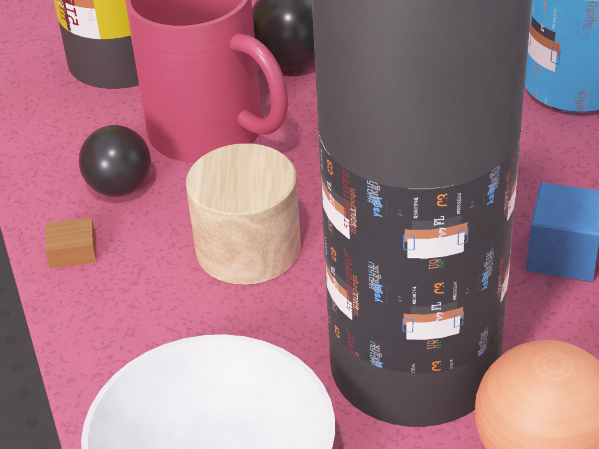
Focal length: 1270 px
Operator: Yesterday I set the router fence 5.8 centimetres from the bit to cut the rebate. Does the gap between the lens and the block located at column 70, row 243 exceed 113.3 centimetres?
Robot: no
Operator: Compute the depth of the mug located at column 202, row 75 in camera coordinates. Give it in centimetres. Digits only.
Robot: 74.6
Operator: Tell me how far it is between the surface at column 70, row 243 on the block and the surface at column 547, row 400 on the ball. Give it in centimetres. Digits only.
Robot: 29.6
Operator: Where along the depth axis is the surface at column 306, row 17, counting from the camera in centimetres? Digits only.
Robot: 81.8
